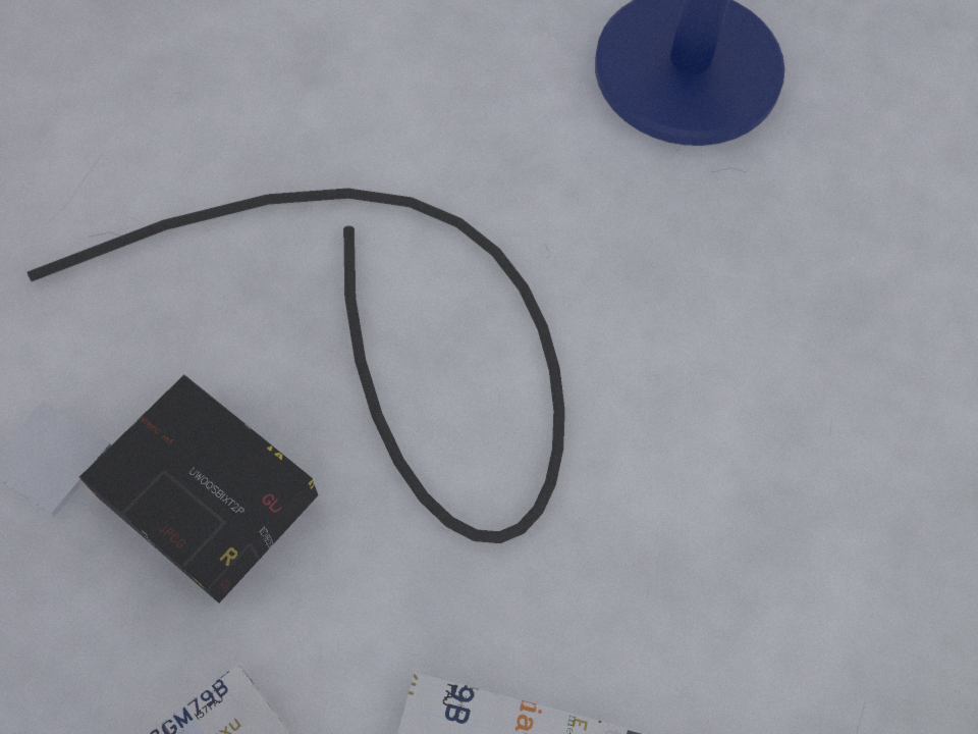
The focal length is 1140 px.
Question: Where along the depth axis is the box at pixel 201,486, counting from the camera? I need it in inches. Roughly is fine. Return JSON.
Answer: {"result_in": 23}

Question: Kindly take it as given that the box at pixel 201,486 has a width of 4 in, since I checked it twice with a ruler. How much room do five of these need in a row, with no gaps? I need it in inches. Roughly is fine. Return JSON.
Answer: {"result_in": 20}

